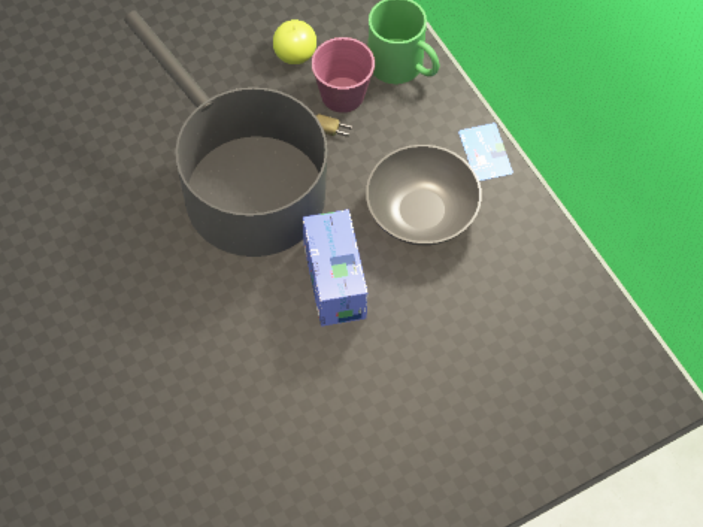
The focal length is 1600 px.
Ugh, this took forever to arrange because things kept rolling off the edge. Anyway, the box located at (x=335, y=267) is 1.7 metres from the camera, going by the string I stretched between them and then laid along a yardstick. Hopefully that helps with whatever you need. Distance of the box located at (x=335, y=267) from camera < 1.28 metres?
no
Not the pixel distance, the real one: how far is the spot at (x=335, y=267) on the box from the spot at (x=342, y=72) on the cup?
about 0.29 metres
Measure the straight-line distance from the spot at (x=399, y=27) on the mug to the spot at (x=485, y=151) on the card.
about 0.19 metres
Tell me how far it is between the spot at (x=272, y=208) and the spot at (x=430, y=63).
about 0.27 metres
